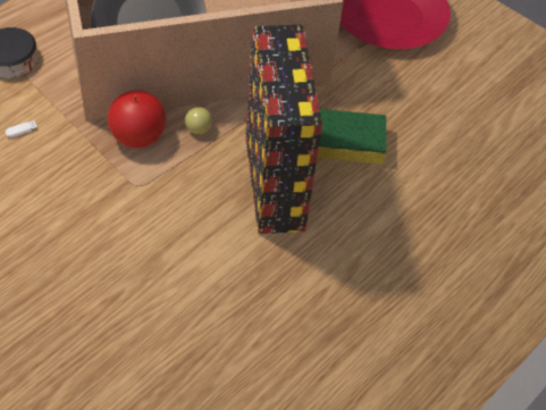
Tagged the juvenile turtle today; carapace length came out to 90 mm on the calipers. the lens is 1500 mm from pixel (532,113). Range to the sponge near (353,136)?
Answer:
About 1408 mm.
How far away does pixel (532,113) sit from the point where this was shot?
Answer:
1500 mm.
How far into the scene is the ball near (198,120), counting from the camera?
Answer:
About 1402 mm.
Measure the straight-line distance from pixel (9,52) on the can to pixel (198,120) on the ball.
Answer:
About 320 mm.
